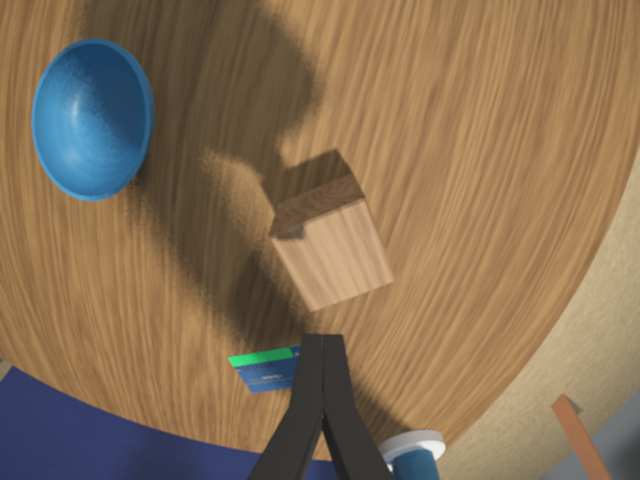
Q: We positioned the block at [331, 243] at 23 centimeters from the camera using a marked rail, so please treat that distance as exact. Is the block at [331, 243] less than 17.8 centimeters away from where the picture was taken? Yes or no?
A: No.
